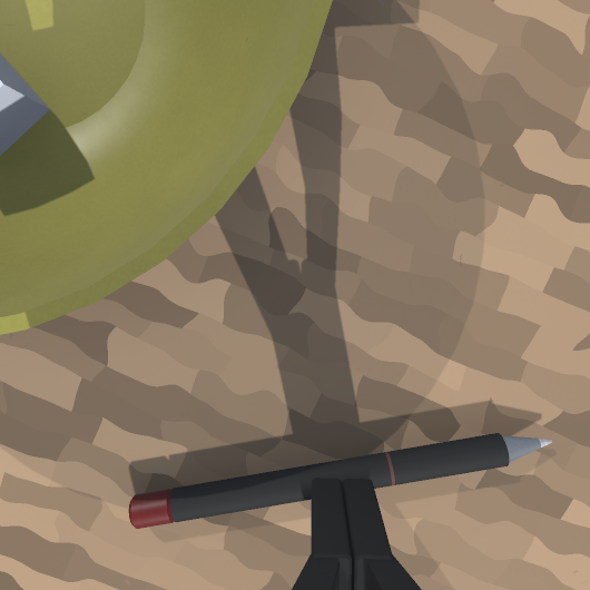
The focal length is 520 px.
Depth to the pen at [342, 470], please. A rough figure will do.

about 0.14 m

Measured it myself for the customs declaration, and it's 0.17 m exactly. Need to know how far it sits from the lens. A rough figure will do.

0.17 m

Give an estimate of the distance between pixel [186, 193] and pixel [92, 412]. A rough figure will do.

about 0.09 m

